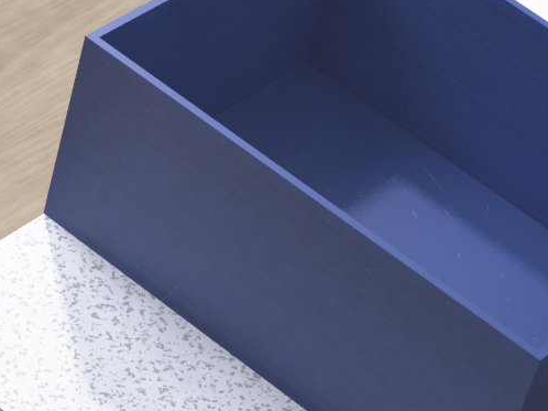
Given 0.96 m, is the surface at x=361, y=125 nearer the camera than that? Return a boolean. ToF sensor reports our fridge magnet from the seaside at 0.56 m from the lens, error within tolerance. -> false
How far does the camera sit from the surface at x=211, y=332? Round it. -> 1.06 m, roughly.
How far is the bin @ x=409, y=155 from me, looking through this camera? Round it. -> About 1.15 m from the camera.
